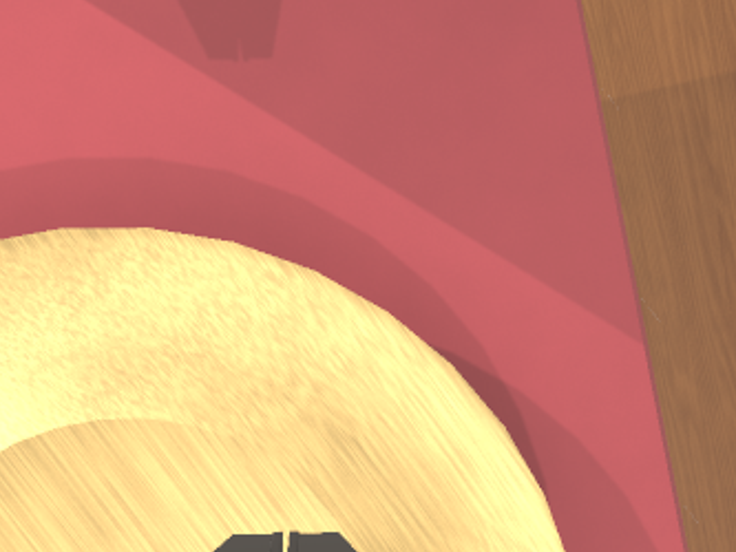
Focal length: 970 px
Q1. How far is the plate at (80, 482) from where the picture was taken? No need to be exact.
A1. approx. 26cm

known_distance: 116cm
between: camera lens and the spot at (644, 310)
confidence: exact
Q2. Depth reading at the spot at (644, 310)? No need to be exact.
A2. 116cm

